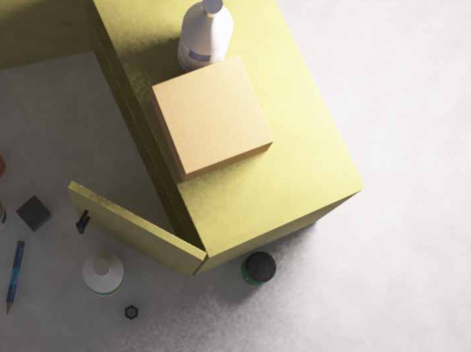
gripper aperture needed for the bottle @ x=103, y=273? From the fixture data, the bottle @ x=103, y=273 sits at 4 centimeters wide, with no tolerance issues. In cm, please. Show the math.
Actual size = 4.0 cm (your figure)
Answer: 4.0 cm
